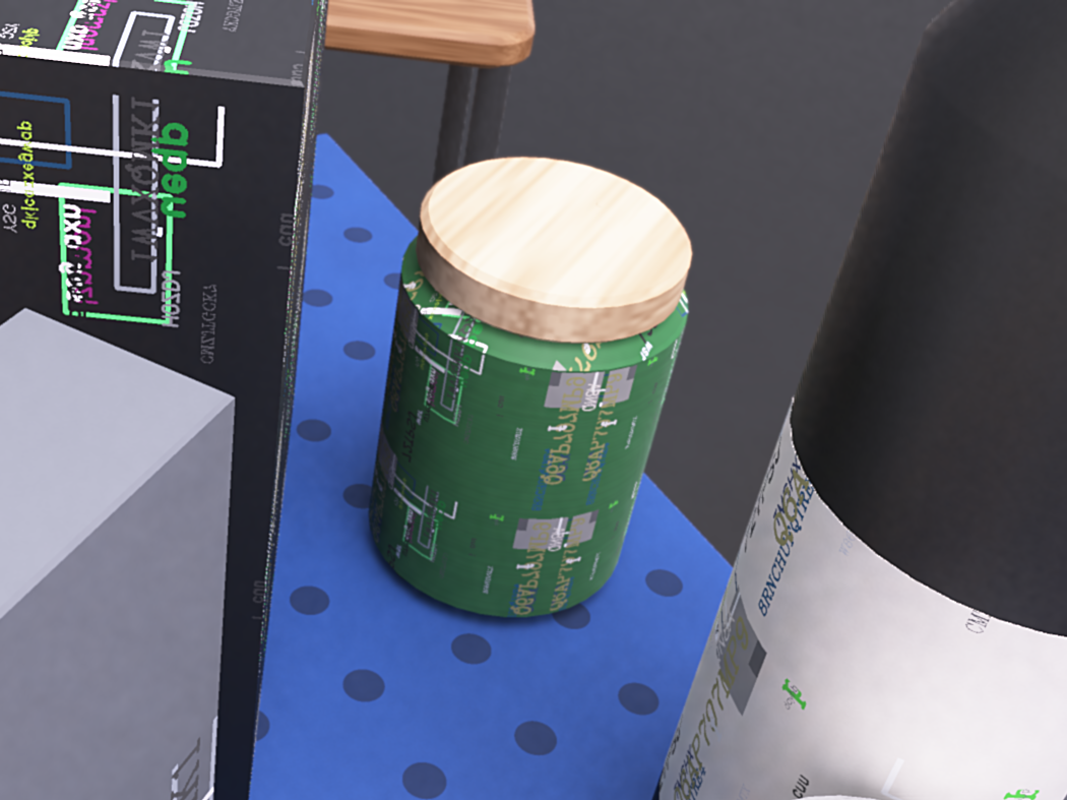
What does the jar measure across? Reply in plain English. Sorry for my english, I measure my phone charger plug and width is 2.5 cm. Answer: 7.8 cm or so.
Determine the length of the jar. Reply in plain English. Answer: Around 13.6 cm, longest side.
